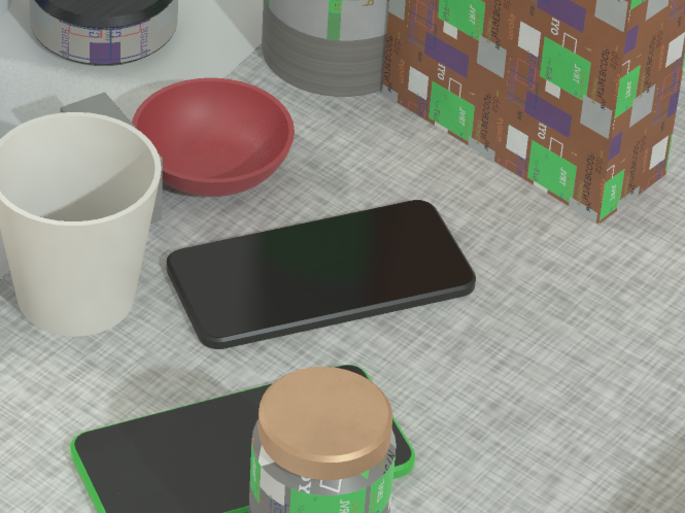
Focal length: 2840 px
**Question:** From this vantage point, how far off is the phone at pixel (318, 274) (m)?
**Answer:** 1.46 m

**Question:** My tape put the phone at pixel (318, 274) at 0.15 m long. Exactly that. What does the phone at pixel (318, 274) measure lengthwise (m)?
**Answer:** 0.15 m

